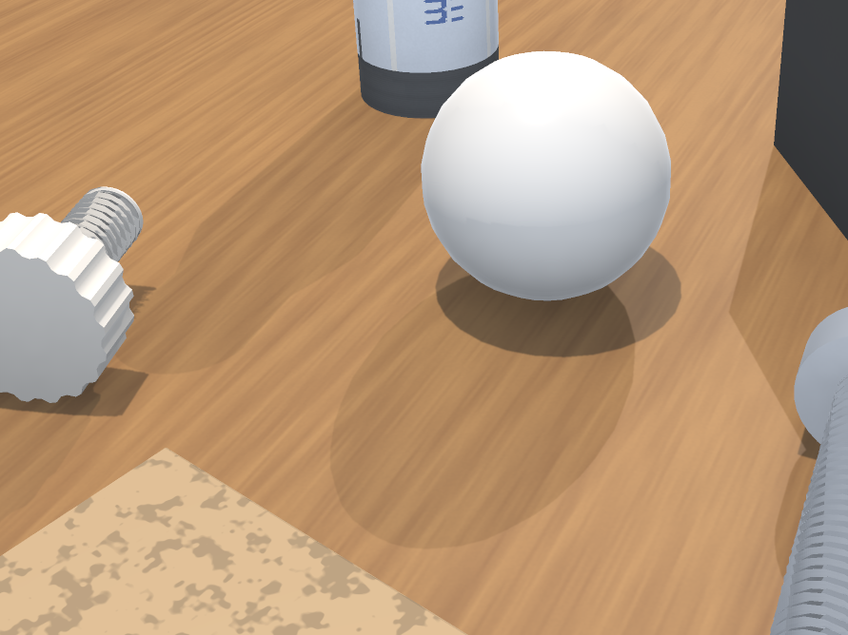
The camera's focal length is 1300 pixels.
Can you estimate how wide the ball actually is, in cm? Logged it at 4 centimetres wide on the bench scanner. 4 cm wide.
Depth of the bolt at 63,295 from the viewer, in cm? The depth is 19 cm.
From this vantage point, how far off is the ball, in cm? Depth: 19.6 cm.
